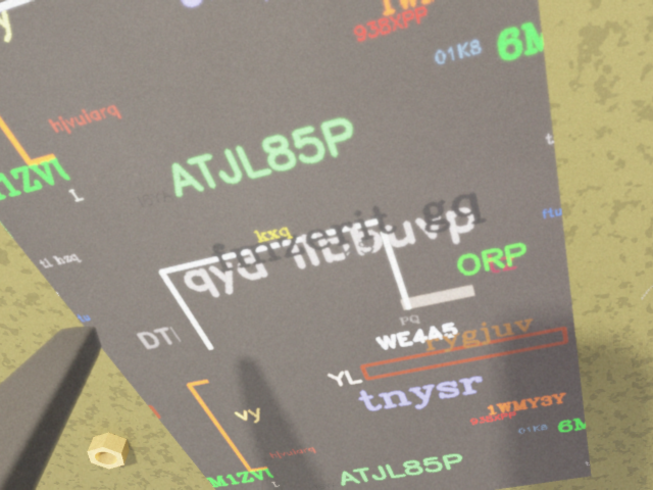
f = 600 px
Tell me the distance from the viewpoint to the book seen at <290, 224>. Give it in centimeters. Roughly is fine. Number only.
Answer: 13
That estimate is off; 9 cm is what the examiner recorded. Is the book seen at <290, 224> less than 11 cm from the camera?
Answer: Yes.
